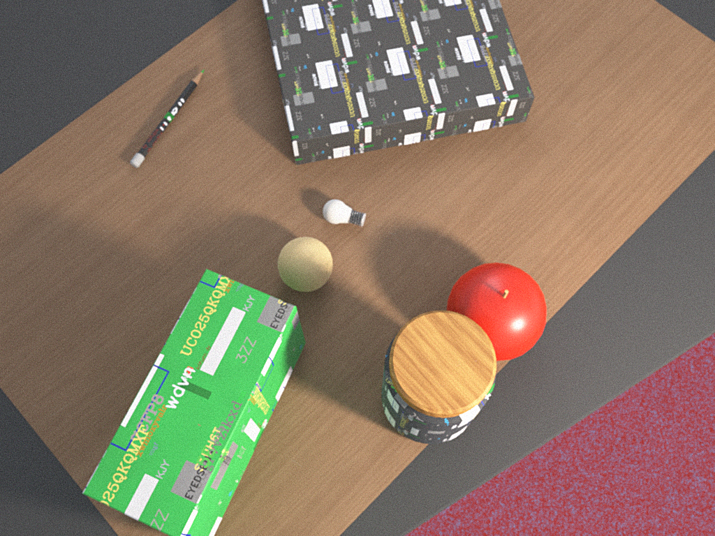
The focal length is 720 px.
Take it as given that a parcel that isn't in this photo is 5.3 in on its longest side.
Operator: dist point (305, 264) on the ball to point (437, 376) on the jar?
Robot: 6 in or so.
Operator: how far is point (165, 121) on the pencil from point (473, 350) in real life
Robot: 13.8 in or so.
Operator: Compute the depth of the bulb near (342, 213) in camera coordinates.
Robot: Roughly 23.1 in.
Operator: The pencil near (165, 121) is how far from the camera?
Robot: About 24.8 in.
